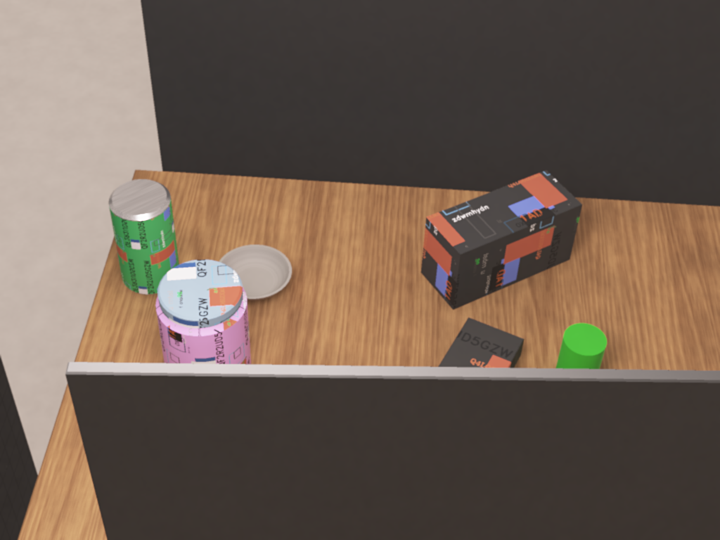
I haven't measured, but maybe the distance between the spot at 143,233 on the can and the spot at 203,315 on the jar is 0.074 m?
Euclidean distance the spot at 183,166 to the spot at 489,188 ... 0.446 m
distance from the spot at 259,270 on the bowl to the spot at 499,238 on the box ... 0.28 m
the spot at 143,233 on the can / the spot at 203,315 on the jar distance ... 0.189 m
